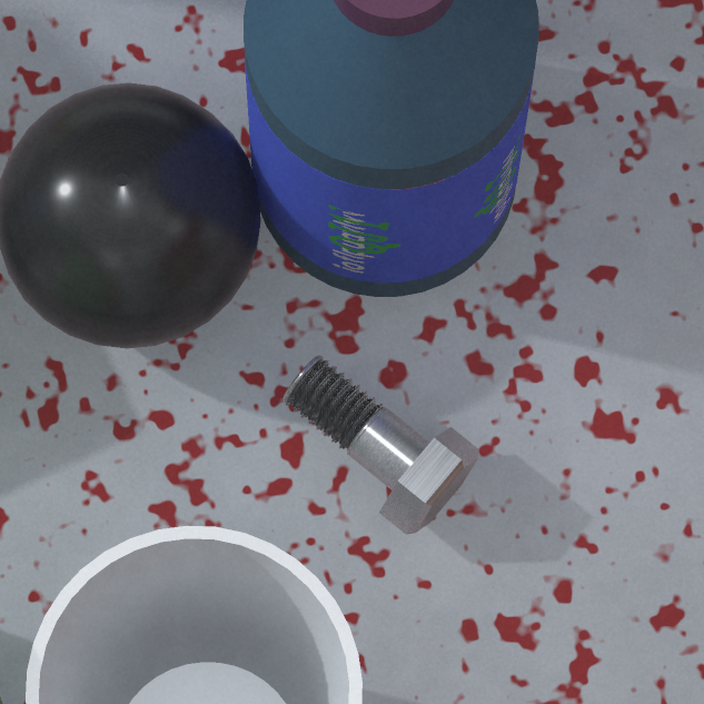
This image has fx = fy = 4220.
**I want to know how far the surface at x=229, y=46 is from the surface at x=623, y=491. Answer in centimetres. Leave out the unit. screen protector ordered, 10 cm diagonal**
15.6

